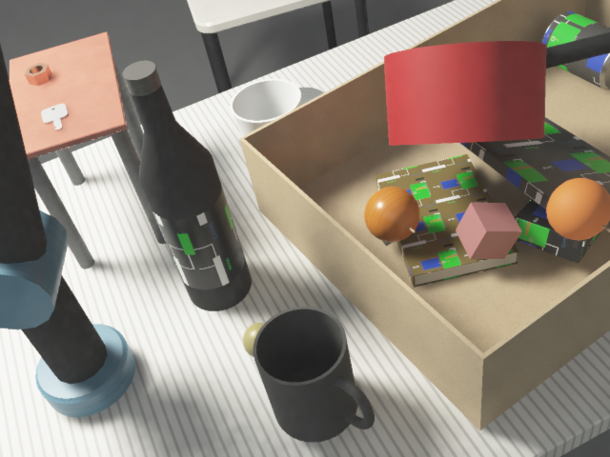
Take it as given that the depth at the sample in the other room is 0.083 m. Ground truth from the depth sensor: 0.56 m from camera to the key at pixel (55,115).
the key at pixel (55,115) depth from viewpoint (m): 0.56
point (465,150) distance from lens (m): 0.667
